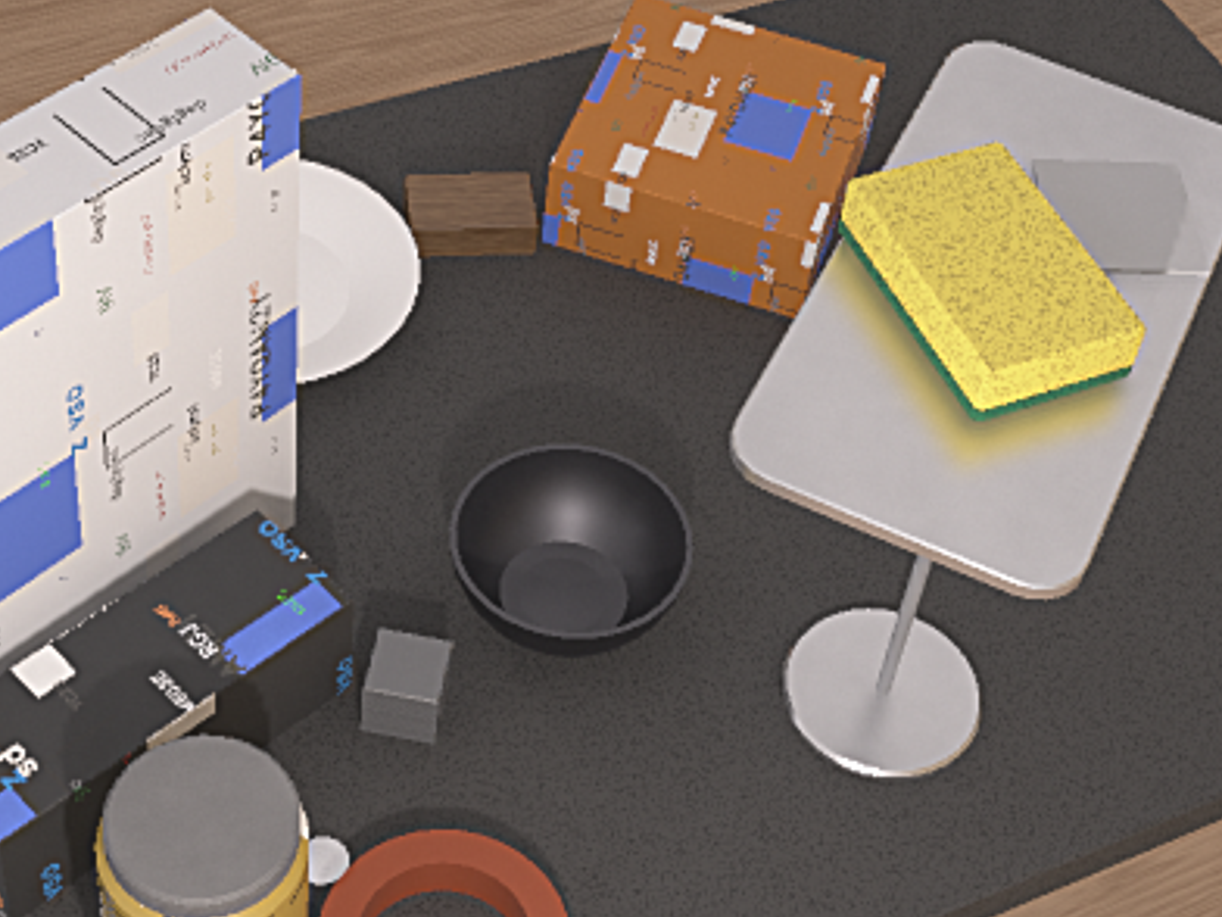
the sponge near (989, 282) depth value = 952 millimeters
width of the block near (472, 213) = 45 millimeters
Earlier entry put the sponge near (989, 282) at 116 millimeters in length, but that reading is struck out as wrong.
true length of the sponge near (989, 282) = 113 millimeters
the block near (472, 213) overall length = 71 millimeters
